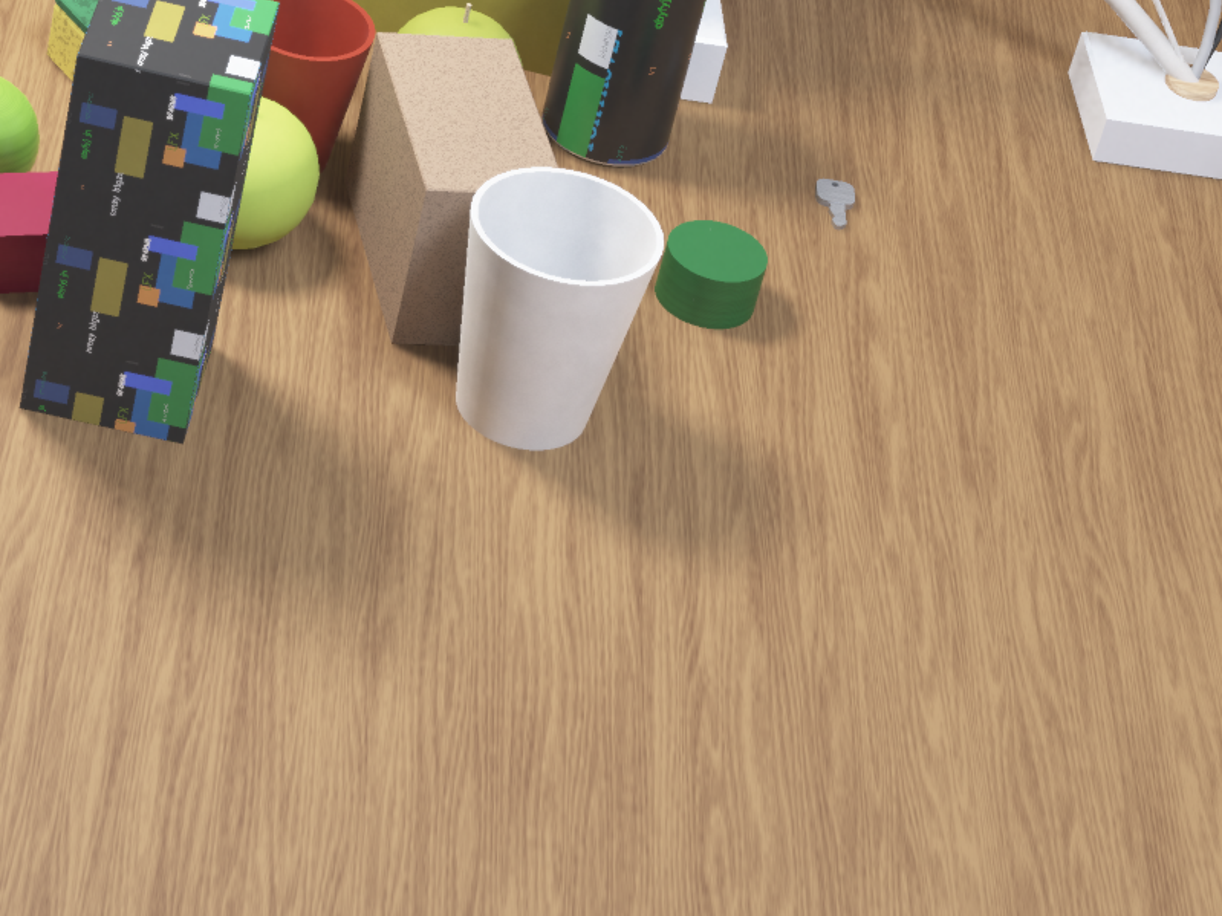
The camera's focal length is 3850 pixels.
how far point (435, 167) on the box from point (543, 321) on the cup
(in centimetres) I'd say 10 cm.
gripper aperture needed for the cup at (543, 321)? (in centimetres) Roughly 8 cm.
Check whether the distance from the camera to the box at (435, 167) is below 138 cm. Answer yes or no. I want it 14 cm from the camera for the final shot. No
